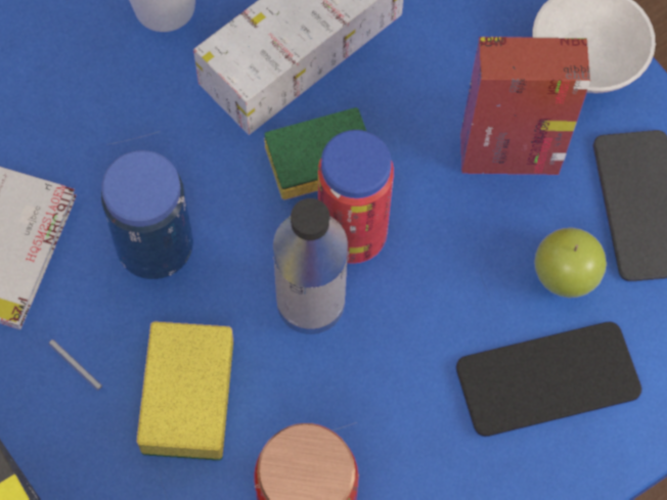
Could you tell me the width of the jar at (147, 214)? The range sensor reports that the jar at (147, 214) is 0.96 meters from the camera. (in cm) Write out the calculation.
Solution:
Depth: about 96.0 cm (given)
Opposite edges: (108, 226), (186, 202)
Span in pixels = sqrt((186 - 108)^2 + (226 - 202)^2) = 82 px
Focal length: about 1530 px
Actual span = depth * span in pixels / focal length = 96.0 * 82 / 1530 = 5.1 cm
